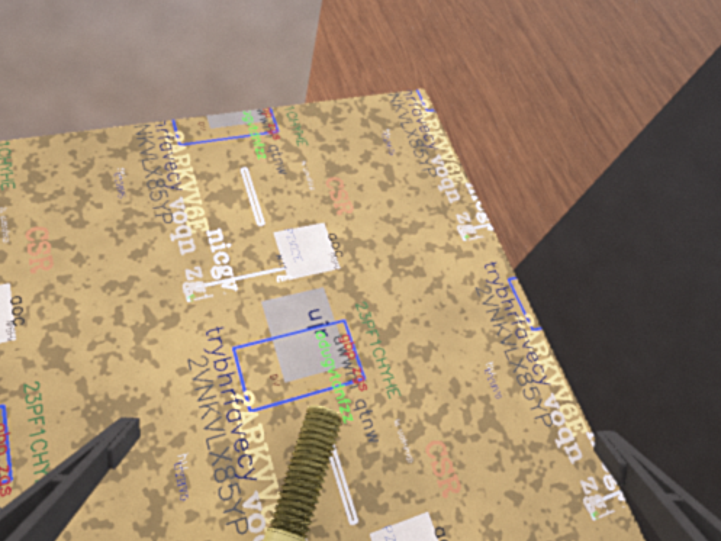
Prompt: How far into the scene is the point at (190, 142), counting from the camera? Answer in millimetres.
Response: 389

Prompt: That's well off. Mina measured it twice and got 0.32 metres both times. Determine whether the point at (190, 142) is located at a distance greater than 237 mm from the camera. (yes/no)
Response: yes

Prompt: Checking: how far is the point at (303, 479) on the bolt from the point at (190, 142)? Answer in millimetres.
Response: 189

